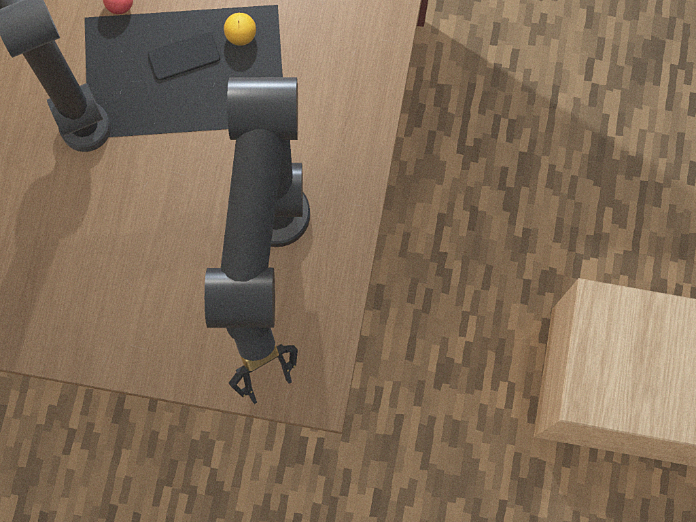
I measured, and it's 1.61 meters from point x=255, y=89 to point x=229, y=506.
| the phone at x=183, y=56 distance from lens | 2.72 meters. |
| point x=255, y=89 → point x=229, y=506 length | 1.61 meters. |
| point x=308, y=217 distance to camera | 2.61 meters. |
